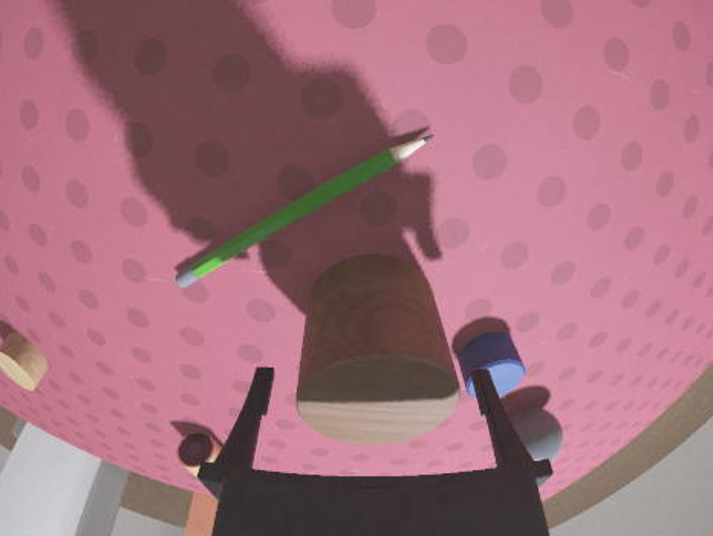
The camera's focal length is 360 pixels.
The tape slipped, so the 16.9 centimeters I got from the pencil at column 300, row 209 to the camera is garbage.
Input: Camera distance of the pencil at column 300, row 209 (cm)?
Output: 12.9
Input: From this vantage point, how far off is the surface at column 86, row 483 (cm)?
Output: 105
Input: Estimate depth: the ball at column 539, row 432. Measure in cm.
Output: 19.5
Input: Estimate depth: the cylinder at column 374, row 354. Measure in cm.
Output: 10.3
